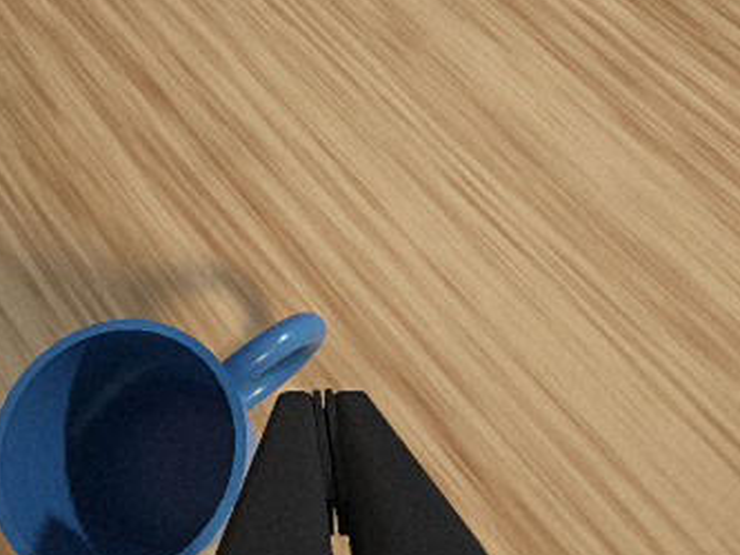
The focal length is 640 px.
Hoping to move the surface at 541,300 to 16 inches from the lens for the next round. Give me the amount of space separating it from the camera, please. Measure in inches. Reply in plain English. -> The depth of the surface at 541,300 is 11.2 inches.
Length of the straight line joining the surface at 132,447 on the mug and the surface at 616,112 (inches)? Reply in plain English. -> The segment joining the surface at 132,447 on the mug and the surface at 616,112 has a length of 10.4 inches.
